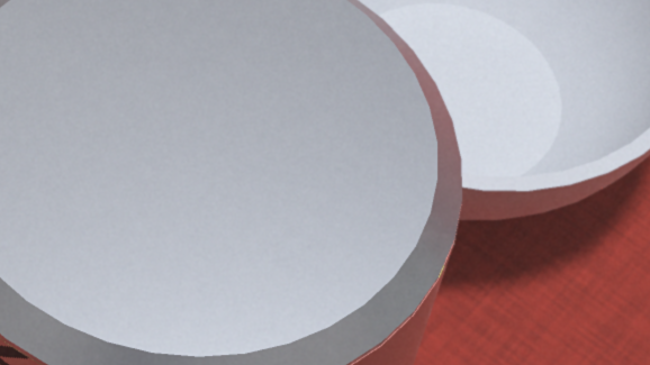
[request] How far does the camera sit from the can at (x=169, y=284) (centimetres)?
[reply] 26.8 cm
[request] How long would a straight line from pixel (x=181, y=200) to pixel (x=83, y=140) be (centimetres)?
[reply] 1.6 cm
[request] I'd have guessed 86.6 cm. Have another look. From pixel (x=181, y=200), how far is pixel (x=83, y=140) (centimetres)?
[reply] 1.6 cm
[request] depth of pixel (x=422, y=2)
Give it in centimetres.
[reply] 43.7 cm
